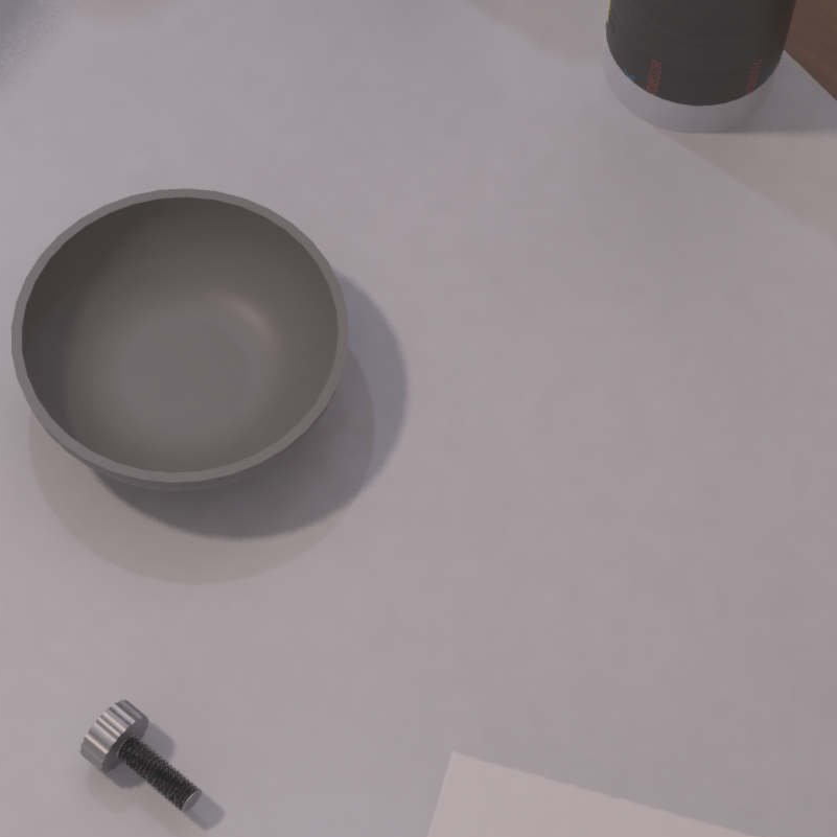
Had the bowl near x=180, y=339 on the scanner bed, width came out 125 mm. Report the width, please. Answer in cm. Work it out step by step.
Actual size = 12.5 cm (from the question)
No estimate is needed, so the answer is 12.5 cm.
